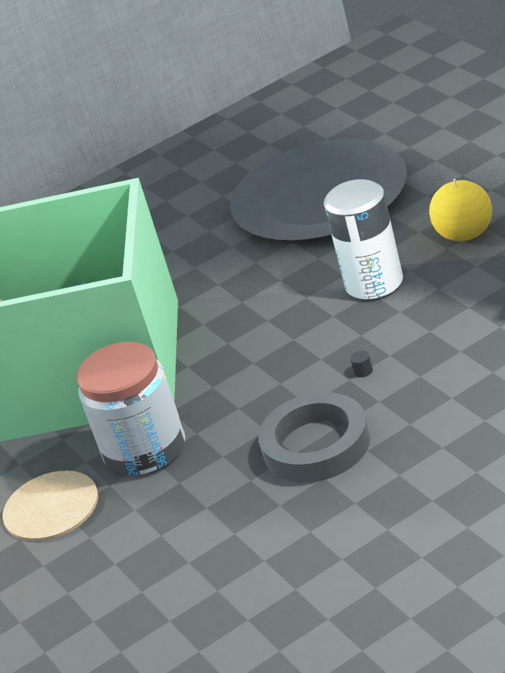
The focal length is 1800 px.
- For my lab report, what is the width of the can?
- ~0.2 feet.
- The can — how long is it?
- ~0.4 feet.
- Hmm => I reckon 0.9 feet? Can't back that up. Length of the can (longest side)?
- ~0.4 feet.
